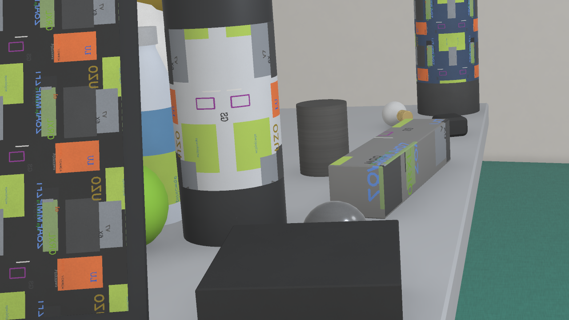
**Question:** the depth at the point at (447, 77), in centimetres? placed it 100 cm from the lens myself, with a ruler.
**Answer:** 100 cm.

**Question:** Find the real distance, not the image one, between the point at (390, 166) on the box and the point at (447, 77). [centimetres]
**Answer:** 40 cm.

